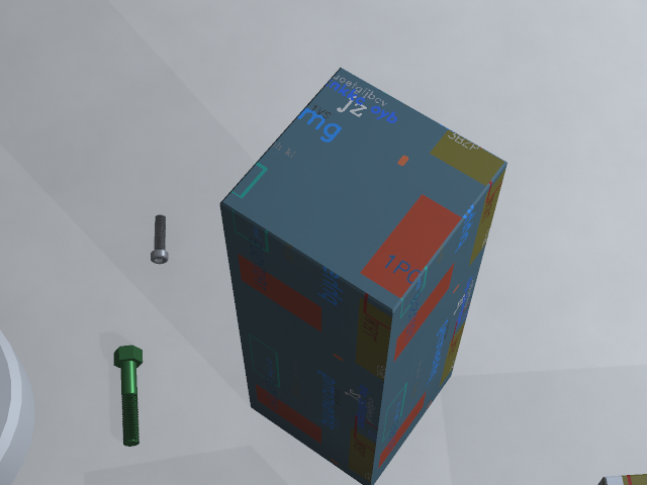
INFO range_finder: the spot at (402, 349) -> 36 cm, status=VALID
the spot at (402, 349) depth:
36 cm
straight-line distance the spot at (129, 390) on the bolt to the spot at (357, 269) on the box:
18.8 cm
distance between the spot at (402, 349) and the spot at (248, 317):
6.4 cm
